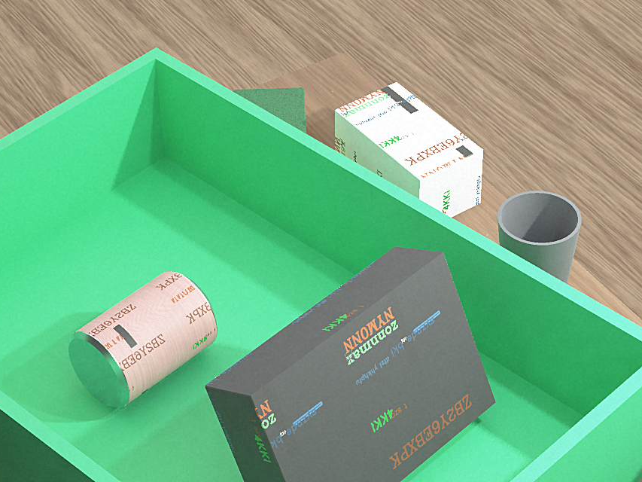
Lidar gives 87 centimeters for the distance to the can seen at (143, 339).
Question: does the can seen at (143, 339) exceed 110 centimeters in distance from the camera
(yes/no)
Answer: No

